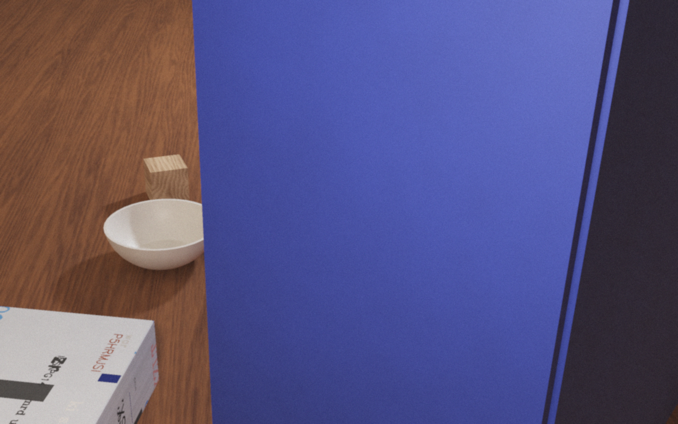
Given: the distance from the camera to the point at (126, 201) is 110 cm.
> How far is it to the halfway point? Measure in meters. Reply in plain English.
That comes to 0.55 m.
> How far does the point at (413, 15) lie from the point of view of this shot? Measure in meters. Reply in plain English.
The point at (413, 15) sits 0.394 m from the camera.
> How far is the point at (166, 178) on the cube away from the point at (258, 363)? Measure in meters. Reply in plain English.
The distance from the point at (166, 178) on the cube to the point at (258, 363) is 0.568 m.
